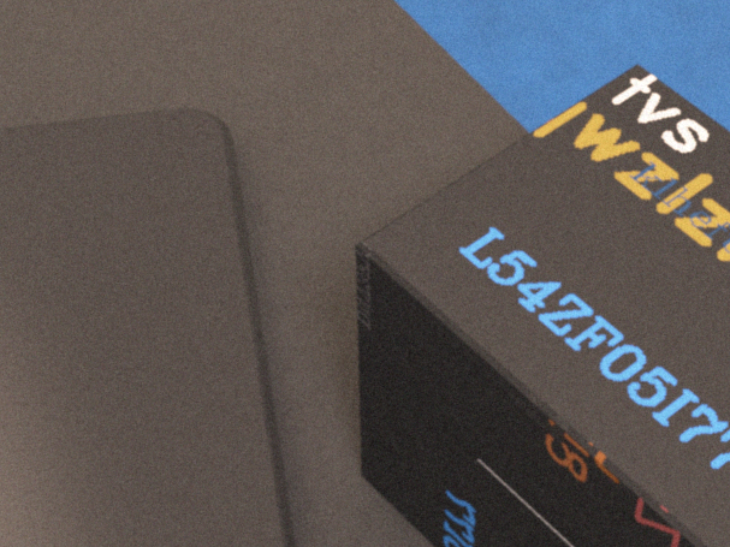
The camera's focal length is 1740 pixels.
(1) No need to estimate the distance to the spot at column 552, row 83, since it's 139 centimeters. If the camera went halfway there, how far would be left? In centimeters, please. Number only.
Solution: 69.5
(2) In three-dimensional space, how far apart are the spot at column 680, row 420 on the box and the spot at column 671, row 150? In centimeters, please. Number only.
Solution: 4.7
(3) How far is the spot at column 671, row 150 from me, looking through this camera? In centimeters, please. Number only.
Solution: 24.3
